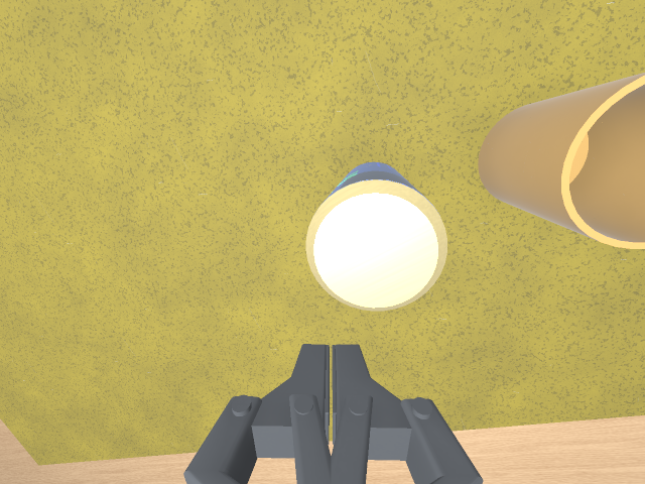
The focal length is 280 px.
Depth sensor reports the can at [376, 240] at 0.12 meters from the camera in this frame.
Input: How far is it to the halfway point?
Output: 0.06 meters.
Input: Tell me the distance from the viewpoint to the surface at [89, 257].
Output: Approx. 0.356 meters.
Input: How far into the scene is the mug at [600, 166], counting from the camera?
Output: Approx. 0.214 meters.
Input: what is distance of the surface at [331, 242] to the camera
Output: Approx. 0.124 meters.
